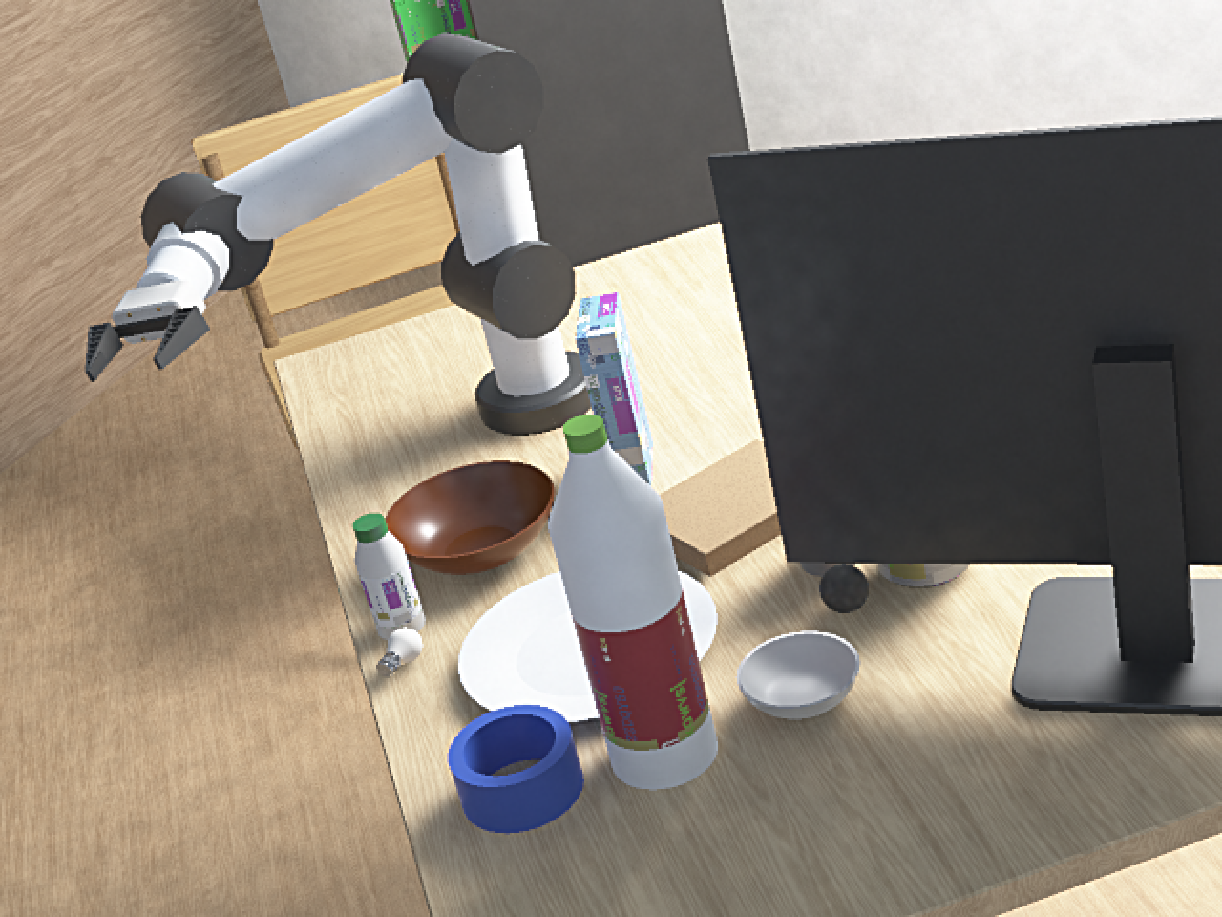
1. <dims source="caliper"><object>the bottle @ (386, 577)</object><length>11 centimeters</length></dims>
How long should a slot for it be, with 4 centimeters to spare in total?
15 centimeters
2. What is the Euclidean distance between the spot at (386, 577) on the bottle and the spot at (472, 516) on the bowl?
approx. 19 centimeters
